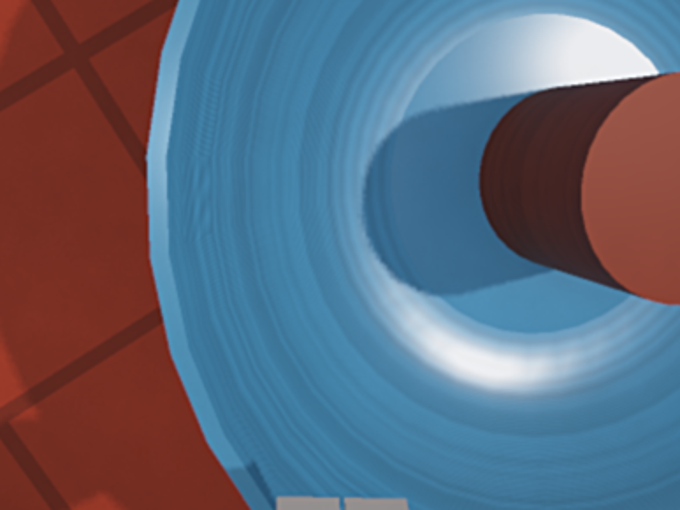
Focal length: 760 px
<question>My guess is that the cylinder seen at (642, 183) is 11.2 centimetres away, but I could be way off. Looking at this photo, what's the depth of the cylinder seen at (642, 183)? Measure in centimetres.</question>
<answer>Approximately 14.4 centimetres.</answer>
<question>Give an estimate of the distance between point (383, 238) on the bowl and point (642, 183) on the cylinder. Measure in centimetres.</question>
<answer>Approximately 5.7 centimetres.</answer>
